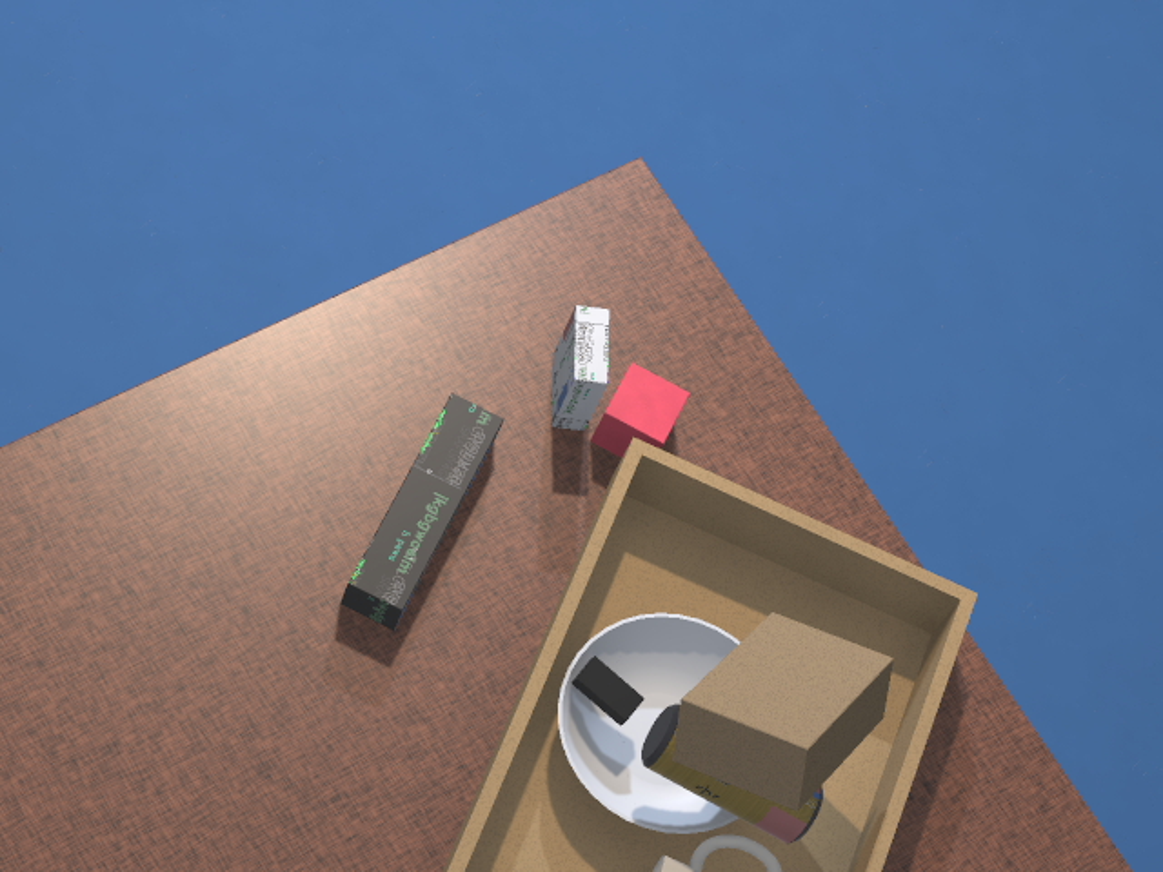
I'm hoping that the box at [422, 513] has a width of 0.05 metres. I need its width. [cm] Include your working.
Depth ≈ 239.2 cm
Opposite edges: (395, 497), (448, 525)
Size in pixels = √((448 - 395)² + (525 - 497)²) = 60 px
Focal length ≈ 3100 px
Actual size = depth × size in pixels / focal length = 239.2 × 60 / 3100 = 4.6 cm
